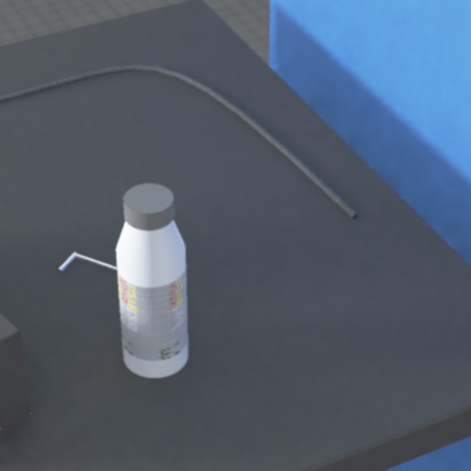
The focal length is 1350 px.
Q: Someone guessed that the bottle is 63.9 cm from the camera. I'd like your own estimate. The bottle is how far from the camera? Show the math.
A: Actual span ≈ 4.1 cm
Opposite edges: (119, 282), (185, 279)
Apparent span = √((185 − 119)² + (282 − 279)²) = 66 px
Distance = focal length × actual span ÷ apparent span = 1350 × 4.1 ÷ 66 = 83.9 cm
